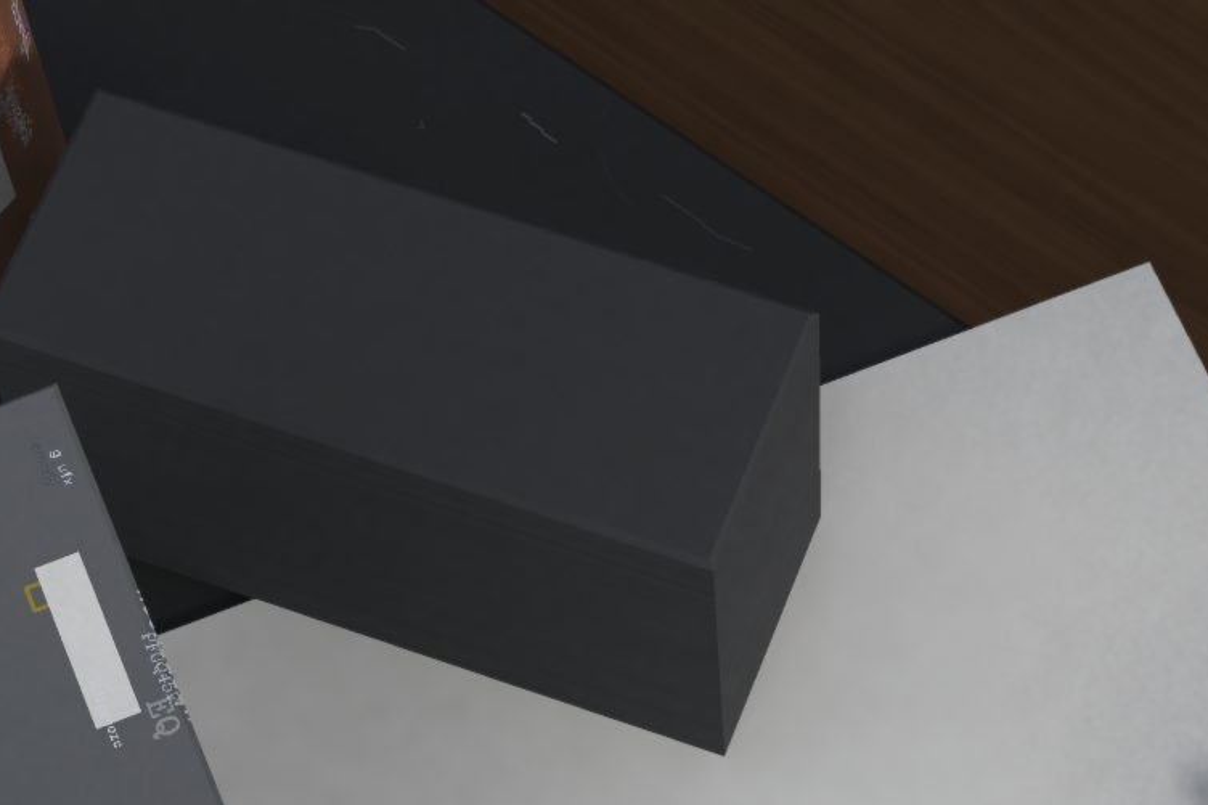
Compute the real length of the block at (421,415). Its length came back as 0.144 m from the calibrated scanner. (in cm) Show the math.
True size ≈ 14.4 cm (as stated)
So the length is 14.4 cm.
